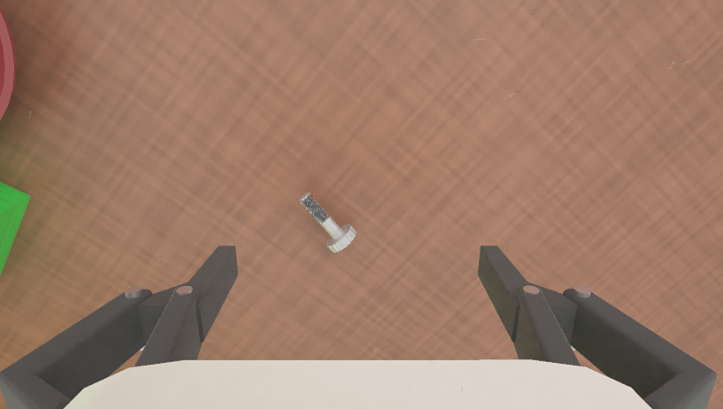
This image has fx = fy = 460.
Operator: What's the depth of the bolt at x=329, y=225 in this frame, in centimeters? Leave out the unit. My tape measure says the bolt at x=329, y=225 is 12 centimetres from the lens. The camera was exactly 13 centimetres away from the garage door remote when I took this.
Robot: 12
